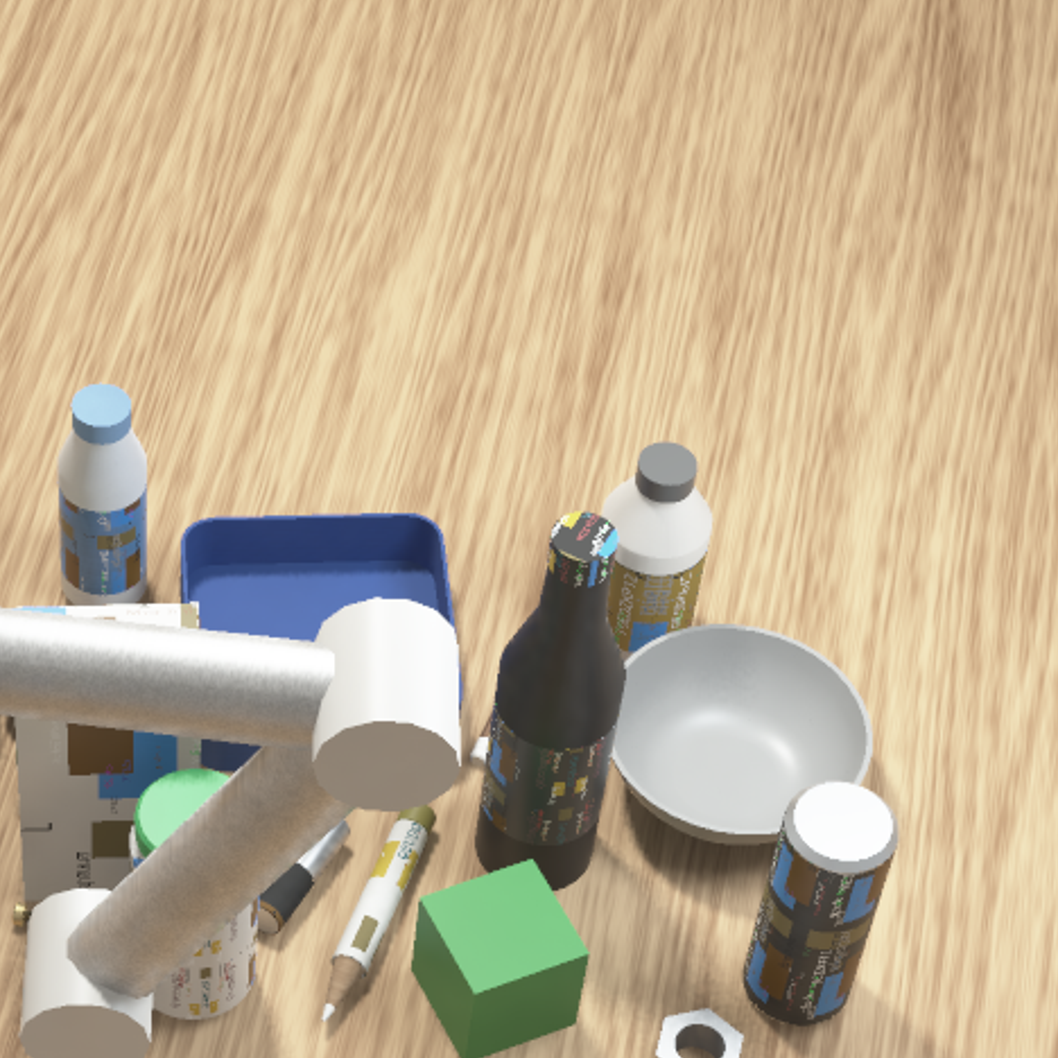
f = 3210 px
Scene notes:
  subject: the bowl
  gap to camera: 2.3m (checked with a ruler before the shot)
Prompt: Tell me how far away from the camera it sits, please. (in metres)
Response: 2.3

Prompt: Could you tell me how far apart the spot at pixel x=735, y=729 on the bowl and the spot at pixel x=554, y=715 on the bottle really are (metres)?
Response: 0.28

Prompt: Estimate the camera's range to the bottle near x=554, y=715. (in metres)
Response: 2.06

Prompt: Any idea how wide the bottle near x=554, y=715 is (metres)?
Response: 0.08

